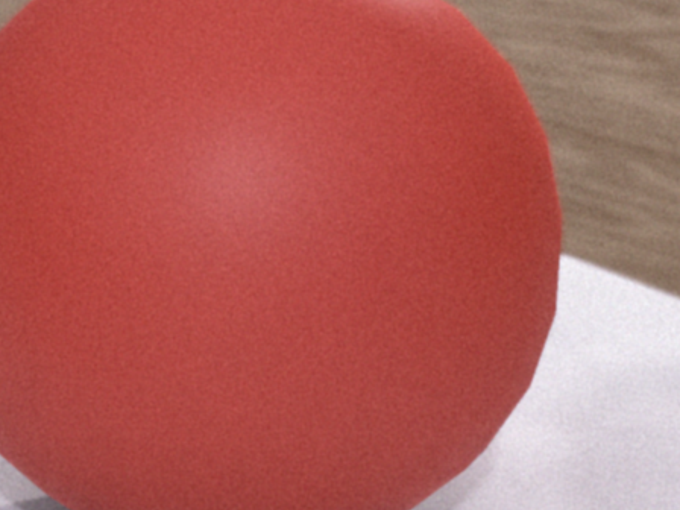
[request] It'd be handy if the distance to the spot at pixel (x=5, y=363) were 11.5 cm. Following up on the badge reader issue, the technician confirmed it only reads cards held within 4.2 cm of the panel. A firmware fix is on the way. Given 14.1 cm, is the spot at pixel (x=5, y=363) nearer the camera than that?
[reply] no
